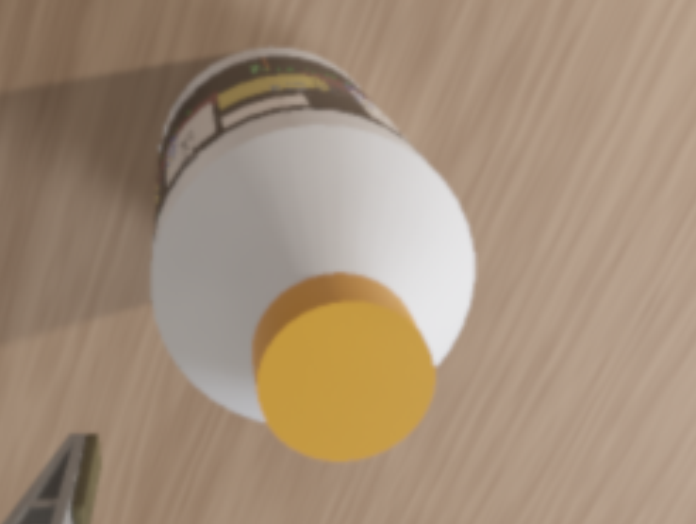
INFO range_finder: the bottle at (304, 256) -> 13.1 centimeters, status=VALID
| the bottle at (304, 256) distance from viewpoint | 13.1 centimeters |
